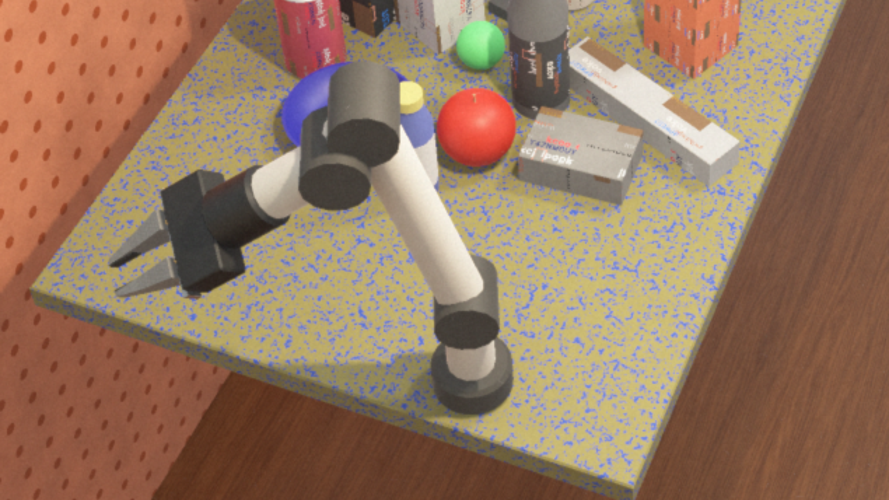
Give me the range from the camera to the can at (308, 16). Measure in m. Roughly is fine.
~1.9 m
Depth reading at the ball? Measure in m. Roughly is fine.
~2 m
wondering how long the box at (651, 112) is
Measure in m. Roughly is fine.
~0.2 m
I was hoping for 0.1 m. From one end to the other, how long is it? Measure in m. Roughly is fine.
~0.2 m
